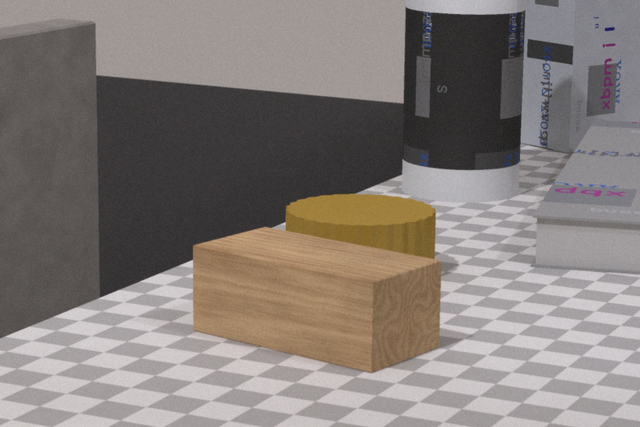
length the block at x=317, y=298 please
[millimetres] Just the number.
85

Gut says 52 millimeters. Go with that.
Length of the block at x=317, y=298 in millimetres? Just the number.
85

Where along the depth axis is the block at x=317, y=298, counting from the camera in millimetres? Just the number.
599

